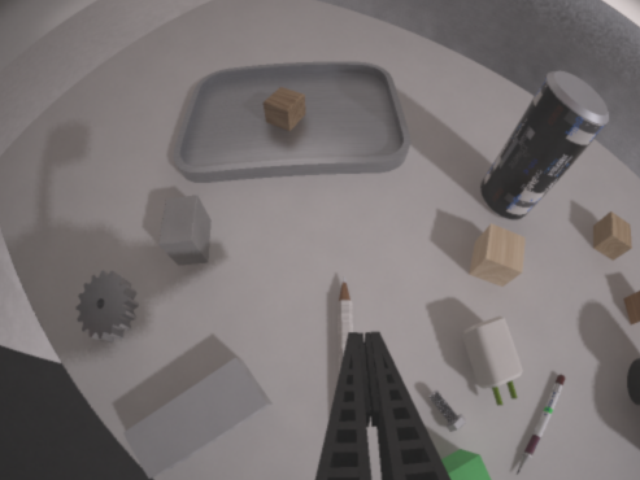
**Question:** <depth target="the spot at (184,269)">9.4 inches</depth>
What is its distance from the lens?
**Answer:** 9.4 inches.

